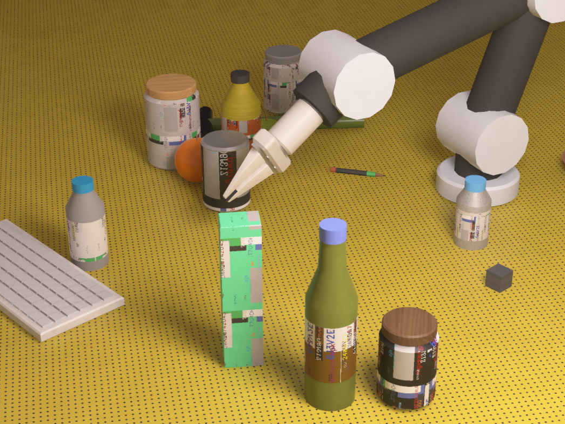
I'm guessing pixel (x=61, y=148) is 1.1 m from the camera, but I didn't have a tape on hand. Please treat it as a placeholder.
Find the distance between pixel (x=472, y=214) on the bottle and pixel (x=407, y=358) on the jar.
About 0.4 m.
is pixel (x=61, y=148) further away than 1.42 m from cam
yes
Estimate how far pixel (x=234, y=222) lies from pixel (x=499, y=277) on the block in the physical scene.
It's about 0.42 m.
